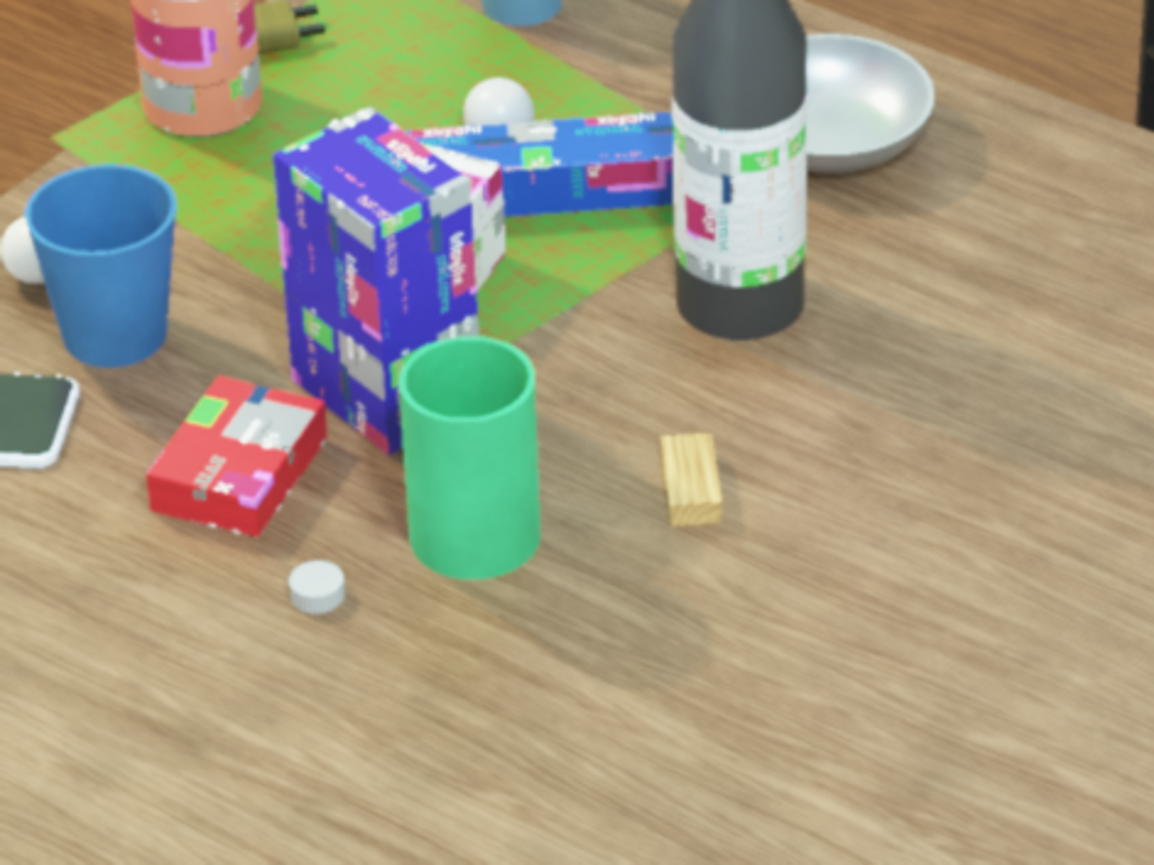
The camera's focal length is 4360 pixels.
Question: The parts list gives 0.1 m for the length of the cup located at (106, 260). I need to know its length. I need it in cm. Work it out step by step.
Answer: True size ≈ 10.0 cm (your figure)
No estimate is needed, so the answer is 10.0 cm.
